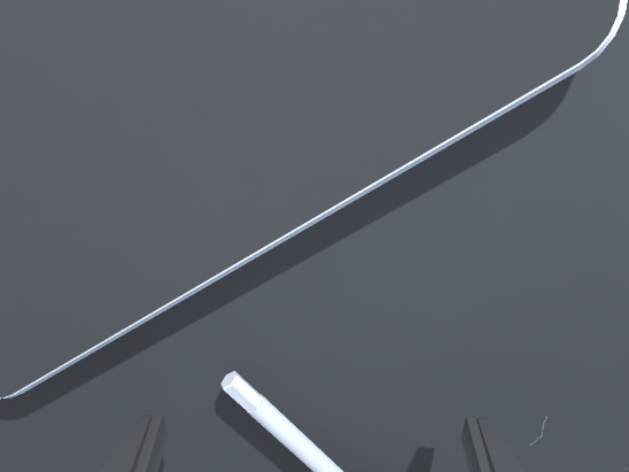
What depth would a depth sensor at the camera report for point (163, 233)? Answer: 10.6 cm
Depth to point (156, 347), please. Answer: 13.3 cm
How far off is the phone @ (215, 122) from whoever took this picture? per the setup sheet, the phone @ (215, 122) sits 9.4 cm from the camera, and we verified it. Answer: 9.4 cm
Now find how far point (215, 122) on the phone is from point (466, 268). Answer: 6.3 cm
